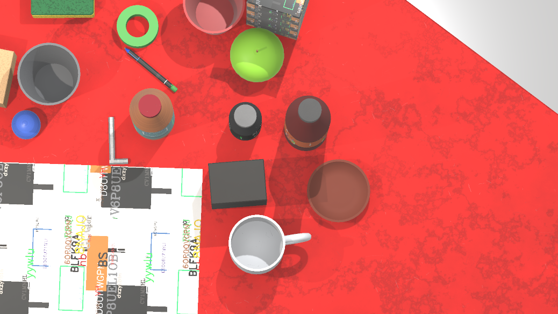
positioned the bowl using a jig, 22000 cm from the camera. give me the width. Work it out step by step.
22000 cm can't be right, so I'll go by the picture.
Depth ≈ 361.8 cm
Endpoints: (316, 168), (360, 212)
Size in pixels = √((360 - 316)² + (212 - 168)²) = 62 px
Focal length ≈ 2650 px
Actual size = depth · size in pixels / focal length = 361.8 · 62 / 2650 = 8.5 cm
